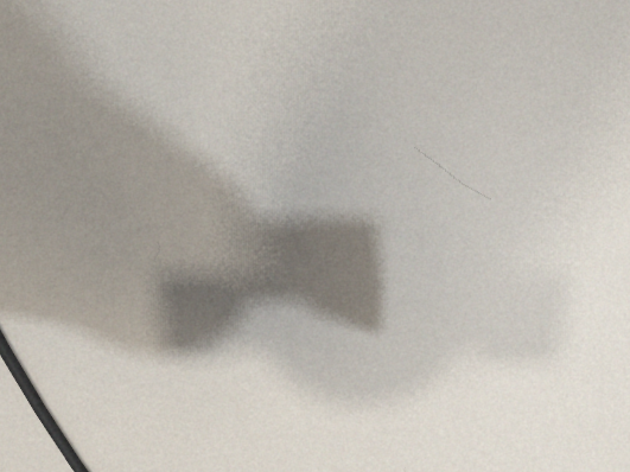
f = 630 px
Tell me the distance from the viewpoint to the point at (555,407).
21.6 centimetres
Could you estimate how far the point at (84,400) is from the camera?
22 centimetres
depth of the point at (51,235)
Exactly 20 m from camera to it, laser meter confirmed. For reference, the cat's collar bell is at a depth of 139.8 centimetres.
About 20.1 centimetres, going by the photo. Is 20 m a typo?
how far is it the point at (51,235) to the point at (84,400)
6 centimetres
